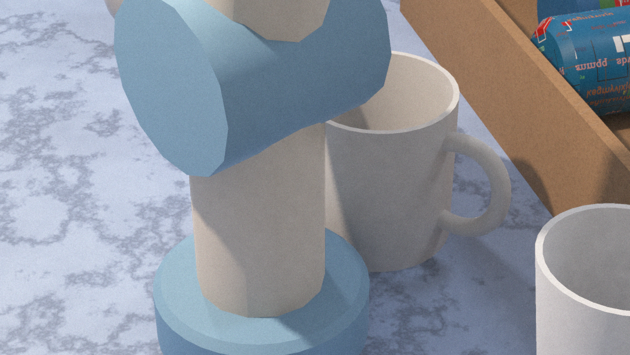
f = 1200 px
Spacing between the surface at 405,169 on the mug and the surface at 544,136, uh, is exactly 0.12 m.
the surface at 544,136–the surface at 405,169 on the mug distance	0.12 m
